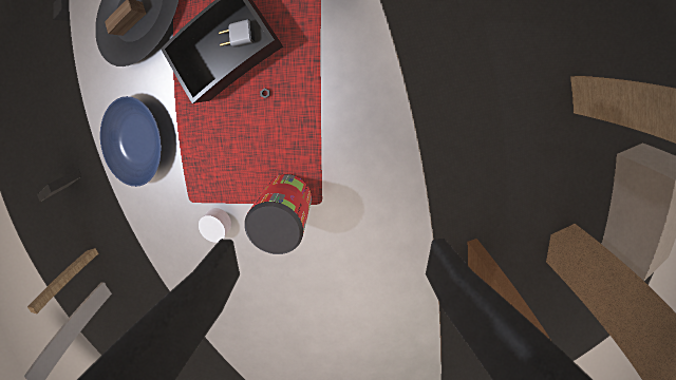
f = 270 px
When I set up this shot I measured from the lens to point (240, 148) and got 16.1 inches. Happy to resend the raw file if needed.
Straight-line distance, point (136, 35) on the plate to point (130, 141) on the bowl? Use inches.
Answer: 8 inches
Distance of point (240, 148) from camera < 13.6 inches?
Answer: no
